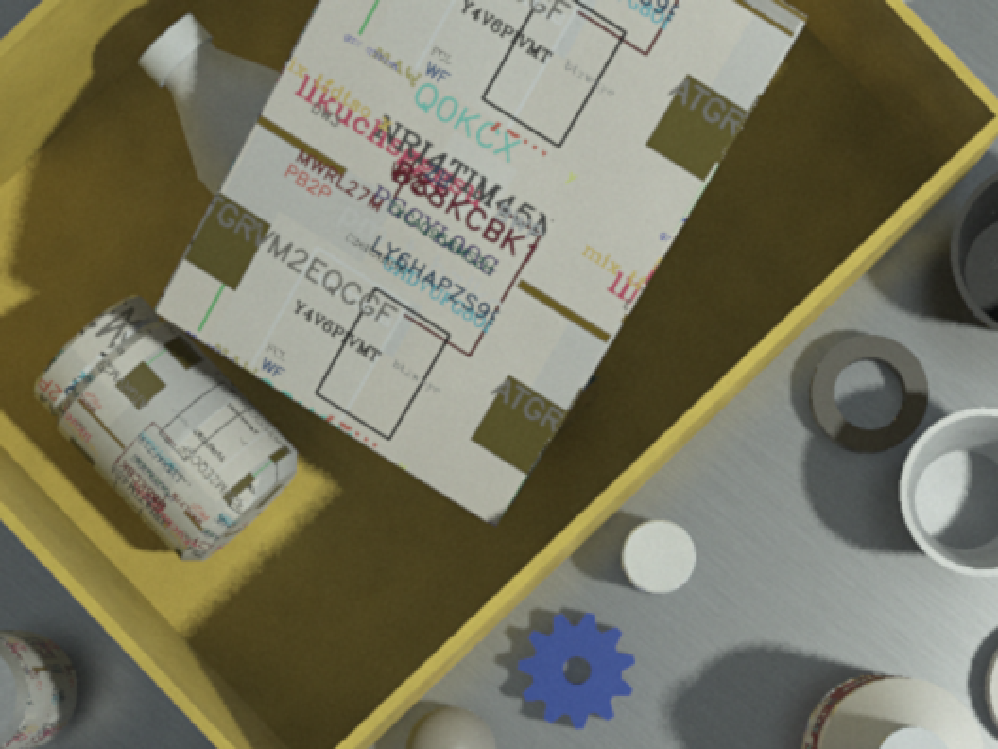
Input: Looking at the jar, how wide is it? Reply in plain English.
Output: Somewhere near 0.07 m.
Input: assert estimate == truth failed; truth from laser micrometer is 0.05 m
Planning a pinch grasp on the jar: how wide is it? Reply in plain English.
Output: 0.05 m wide.
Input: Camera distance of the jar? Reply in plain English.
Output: 1.01 m from the camera.
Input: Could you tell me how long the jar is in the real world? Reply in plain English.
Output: It's 0.08 m long.
